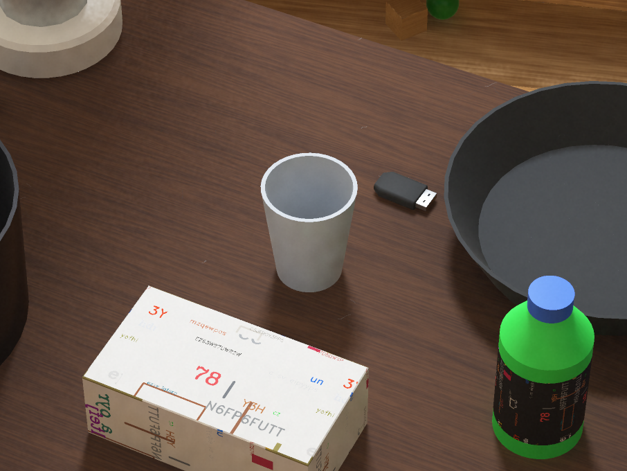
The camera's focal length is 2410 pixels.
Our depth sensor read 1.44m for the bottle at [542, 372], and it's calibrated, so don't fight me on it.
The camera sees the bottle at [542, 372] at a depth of 1.44m.
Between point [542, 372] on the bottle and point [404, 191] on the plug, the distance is 0.25m.
